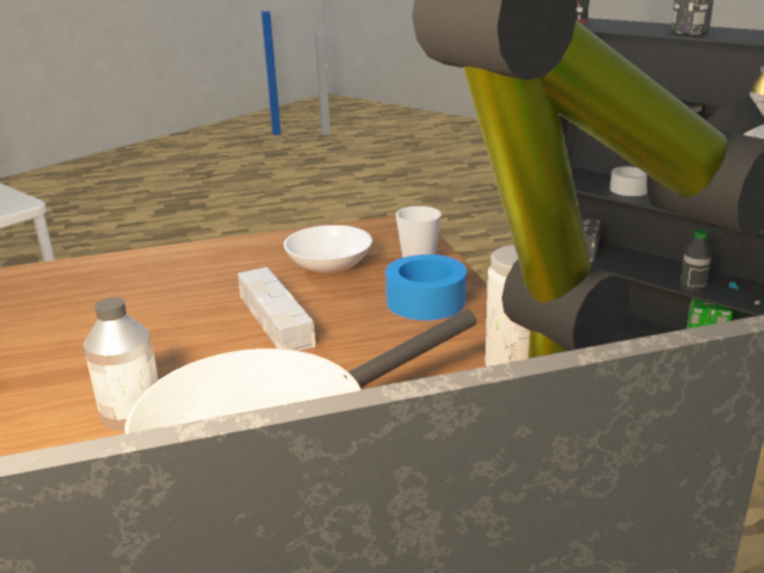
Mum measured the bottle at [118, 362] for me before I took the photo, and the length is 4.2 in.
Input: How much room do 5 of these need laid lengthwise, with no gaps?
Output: 21 in
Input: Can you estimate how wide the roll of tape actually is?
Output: 3.8 in
